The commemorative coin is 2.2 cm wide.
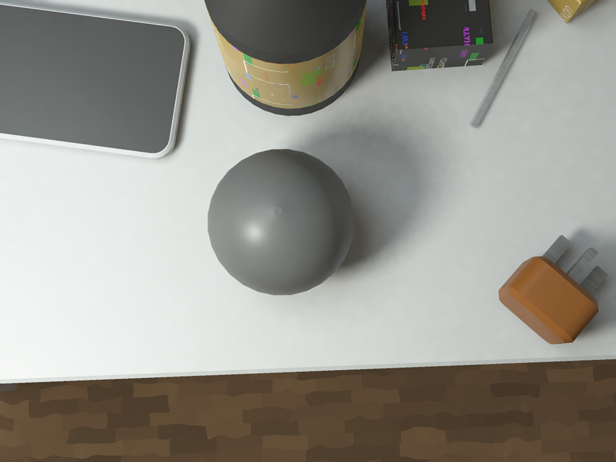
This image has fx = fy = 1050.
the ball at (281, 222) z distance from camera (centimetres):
44.5
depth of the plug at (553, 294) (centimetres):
46.4
